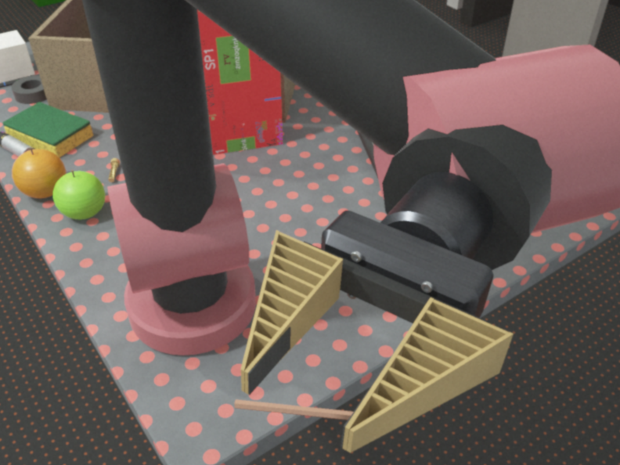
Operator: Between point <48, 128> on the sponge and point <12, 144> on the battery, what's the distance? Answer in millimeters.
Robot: about 55 millimeters
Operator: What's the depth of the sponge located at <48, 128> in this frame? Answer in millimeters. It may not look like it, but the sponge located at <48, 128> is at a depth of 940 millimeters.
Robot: 940 millimeters
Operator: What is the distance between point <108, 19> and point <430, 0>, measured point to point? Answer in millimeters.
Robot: about 3545 millimeters
